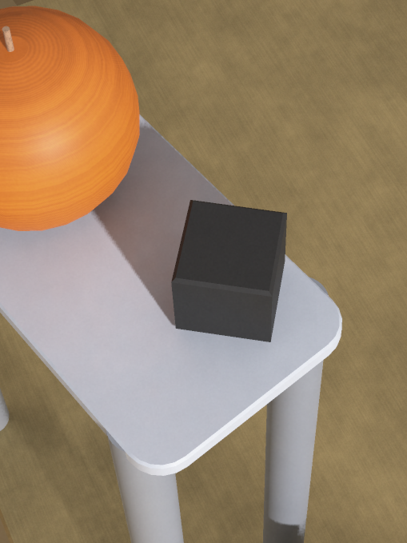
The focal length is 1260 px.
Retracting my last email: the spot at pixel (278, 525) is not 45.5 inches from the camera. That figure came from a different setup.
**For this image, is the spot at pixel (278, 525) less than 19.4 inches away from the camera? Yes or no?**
no

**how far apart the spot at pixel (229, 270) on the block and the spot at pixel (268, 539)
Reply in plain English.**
Taking depth into account, the spot at pixel (229, 270) on the block and the spot at pixel (268, 539) are 10.7 inches apart.

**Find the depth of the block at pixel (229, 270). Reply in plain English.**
The block at pixel (229, 270) sits 17.1 inches from the camera.

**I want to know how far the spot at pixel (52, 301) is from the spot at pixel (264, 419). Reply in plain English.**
The spot at pixel (52, 301) and the spot at pixel (264, 419) are 11.8 inches apart.

